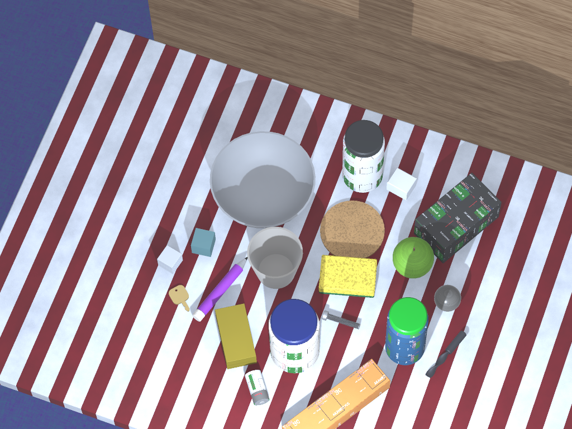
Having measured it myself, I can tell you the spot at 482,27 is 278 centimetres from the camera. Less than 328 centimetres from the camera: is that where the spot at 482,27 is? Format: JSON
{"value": true}
